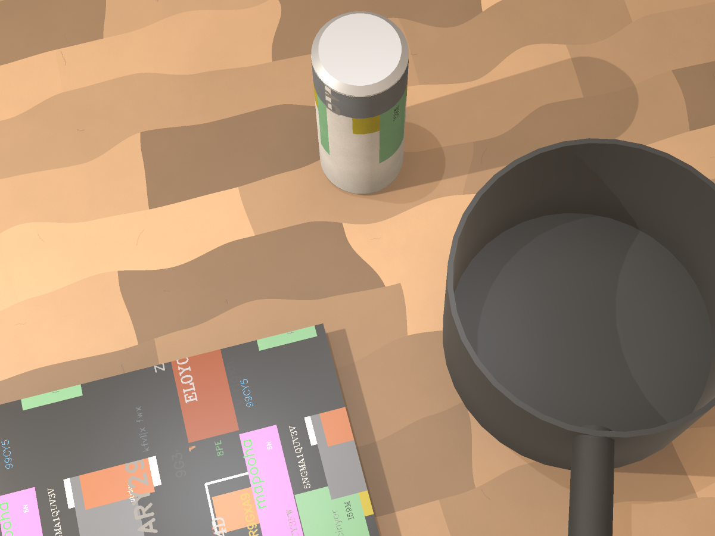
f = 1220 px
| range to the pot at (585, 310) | 74.2 centimetres |
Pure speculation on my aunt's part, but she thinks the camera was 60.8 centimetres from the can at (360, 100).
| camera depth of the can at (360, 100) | 65.8 centimetres |
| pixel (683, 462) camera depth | 71.2 centimetres |
